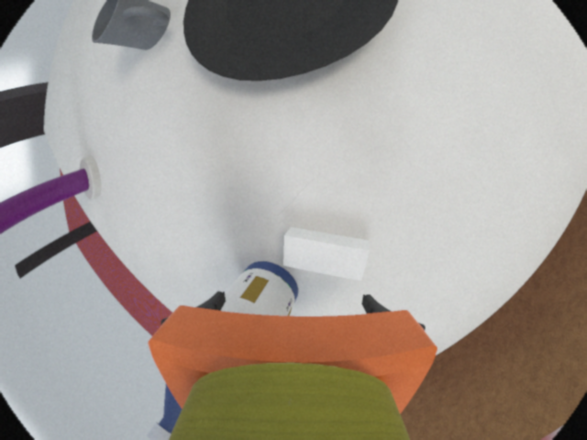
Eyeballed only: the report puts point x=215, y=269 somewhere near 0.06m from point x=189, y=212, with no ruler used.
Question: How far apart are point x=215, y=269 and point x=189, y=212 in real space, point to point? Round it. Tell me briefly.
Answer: A straight line from point x=215, y=269 to point x=189, y=212 would be 0.08m long.

